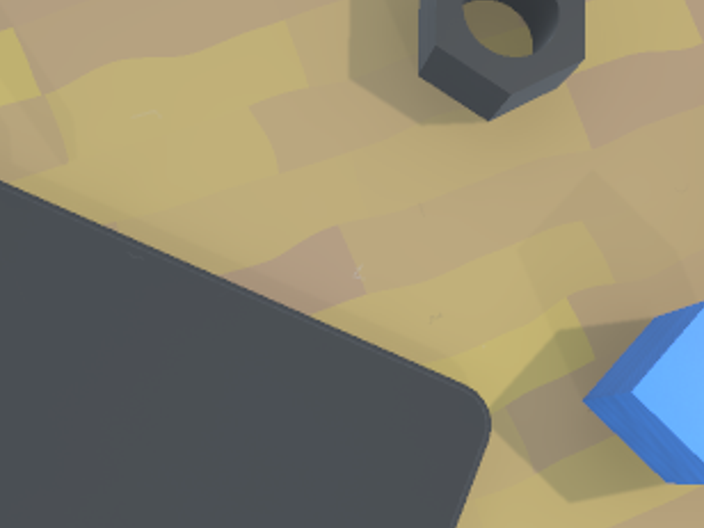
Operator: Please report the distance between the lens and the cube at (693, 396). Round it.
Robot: 9 inches
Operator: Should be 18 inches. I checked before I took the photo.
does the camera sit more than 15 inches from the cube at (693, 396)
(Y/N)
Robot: Y
